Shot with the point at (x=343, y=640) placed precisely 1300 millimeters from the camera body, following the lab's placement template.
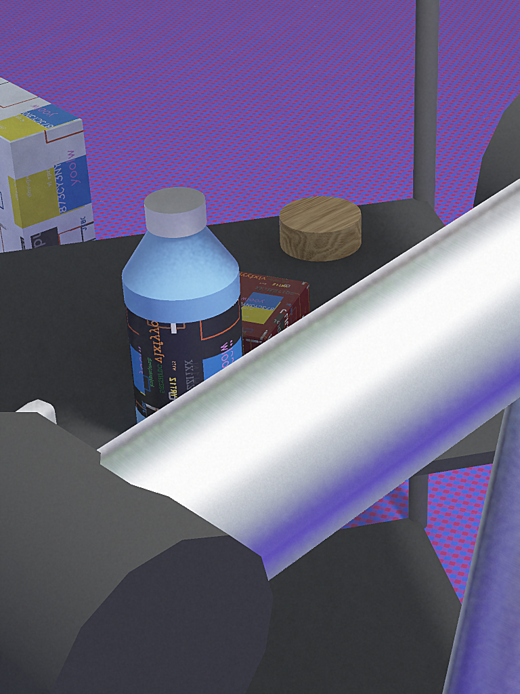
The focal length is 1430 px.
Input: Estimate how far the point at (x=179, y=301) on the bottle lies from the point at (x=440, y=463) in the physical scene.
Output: 201 millimeters
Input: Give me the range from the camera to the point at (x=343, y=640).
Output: 1300 millimeters
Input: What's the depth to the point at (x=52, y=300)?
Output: 1131 millimeters
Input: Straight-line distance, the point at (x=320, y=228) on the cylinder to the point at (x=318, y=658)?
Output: 394 millimeters
